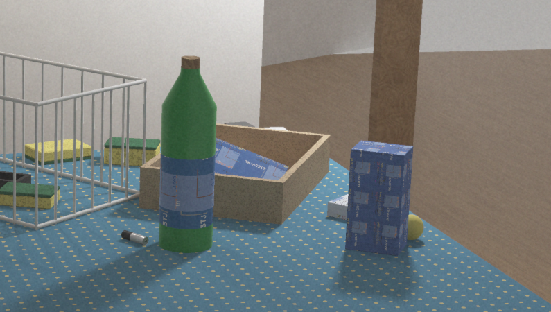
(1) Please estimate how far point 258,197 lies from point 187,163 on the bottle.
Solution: 0.24 meters.
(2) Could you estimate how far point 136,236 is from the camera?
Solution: 2.39 meters.
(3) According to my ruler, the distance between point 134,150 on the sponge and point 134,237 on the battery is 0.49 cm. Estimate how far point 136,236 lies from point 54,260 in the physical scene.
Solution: 0.16 meters.
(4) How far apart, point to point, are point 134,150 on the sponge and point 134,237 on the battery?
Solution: 0.49 cm can't be right. It looks like about 0.49 meters.
